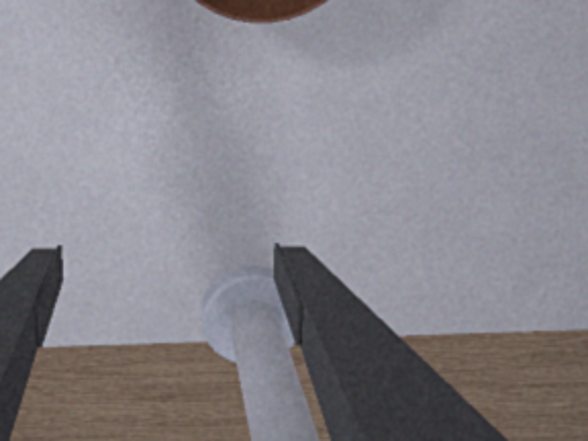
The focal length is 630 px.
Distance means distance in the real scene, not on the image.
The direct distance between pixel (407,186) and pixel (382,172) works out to 3 centimeters.
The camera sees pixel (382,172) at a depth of 57 centimeters.
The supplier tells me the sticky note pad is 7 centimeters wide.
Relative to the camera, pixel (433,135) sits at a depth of 57 centimeters.
